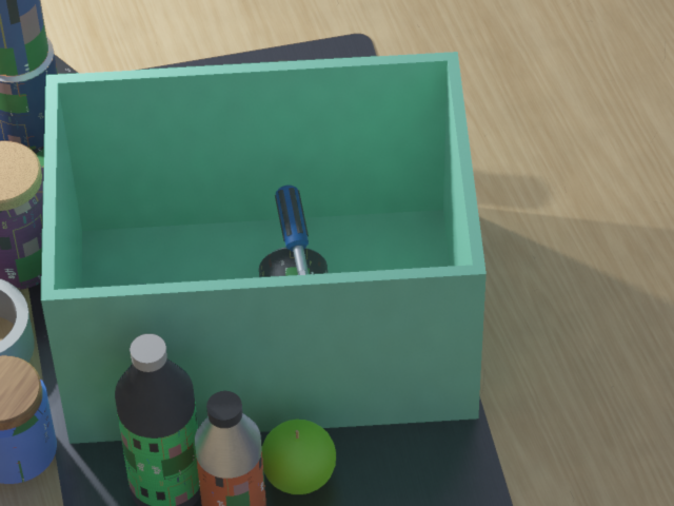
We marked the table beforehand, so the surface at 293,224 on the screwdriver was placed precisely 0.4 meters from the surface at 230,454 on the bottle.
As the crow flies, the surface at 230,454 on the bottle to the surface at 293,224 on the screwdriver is 0.4 meters.
